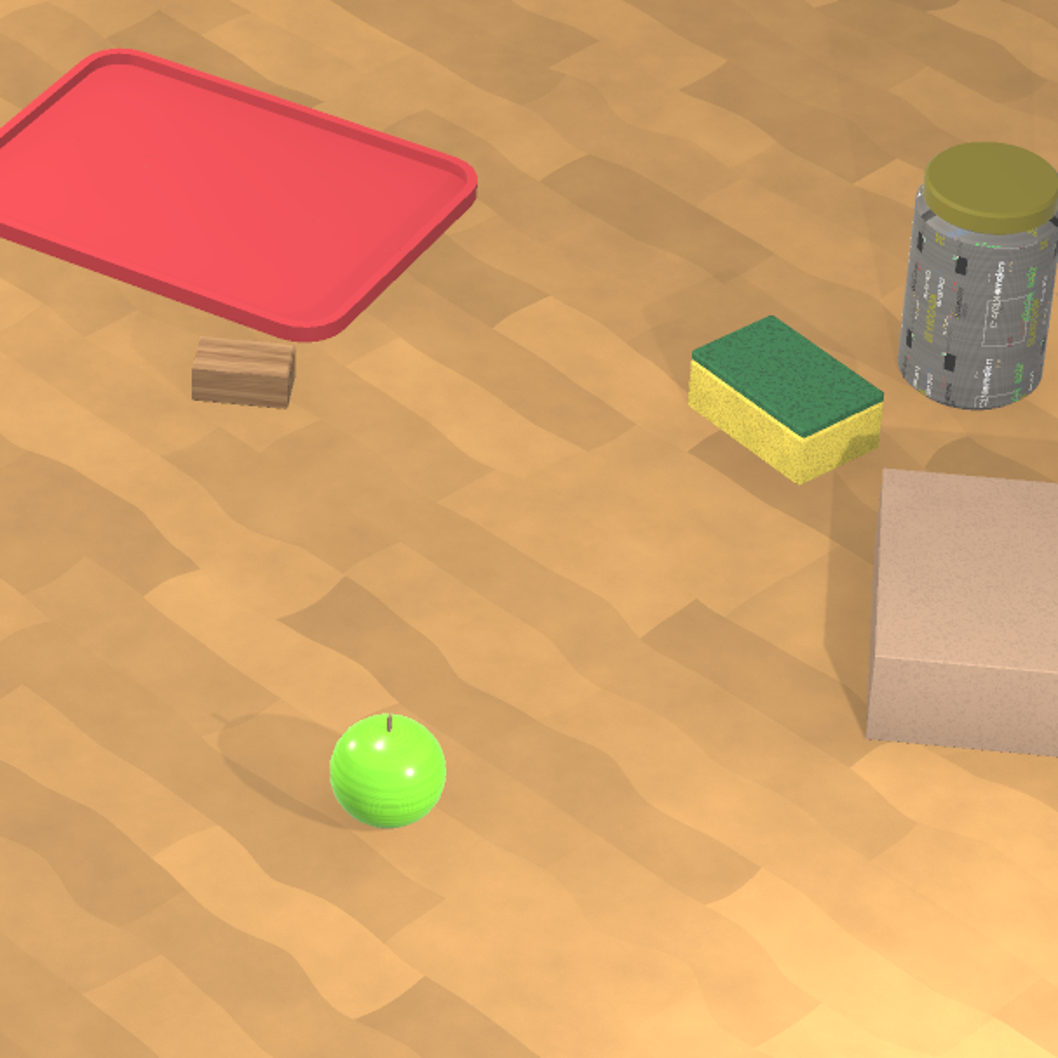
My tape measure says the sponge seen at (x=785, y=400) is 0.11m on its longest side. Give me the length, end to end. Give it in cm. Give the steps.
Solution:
Physical size = 11.0 cm (given)
There's nothing to calculate: the length is 11.0 cm.
